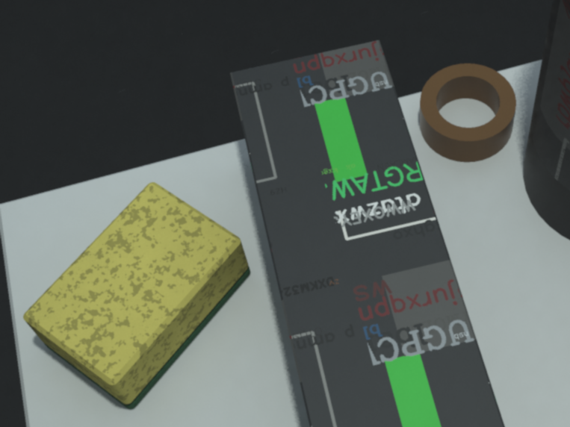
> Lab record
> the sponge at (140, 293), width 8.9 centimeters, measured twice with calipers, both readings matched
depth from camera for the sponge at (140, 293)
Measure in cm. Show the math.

Actual size: about 8.9 cm (as stated)
Endpoints: (74, 366), (205, 215)
Apparent size = sqrt((205 - 74)^2 + (366 - 215)^2) = 200 px
Focal length: about 990 px
Distance from the camera = focal length * actual size / apparent size = 990 * 8.9 / 200 = 44.1 cm
